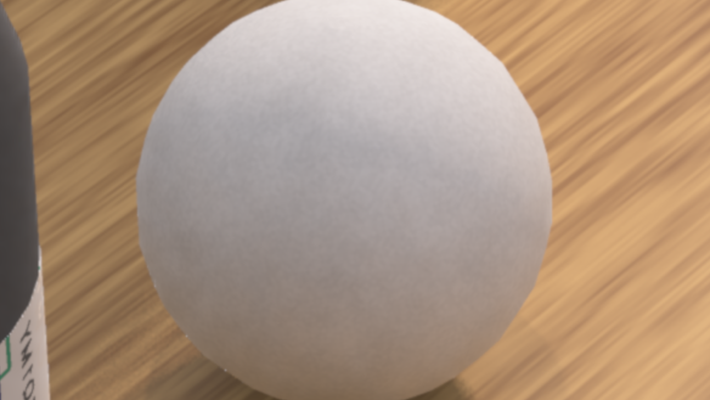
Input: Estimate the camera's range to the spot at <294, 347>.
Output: 71.6 cm
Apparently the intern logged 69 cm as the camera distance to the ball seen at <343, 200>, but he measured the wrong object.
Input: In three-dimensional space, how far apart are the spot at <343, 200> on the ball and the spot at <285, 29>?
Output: 2.7 cm
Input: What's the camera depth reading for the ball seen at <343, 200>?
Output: 70.7 cm
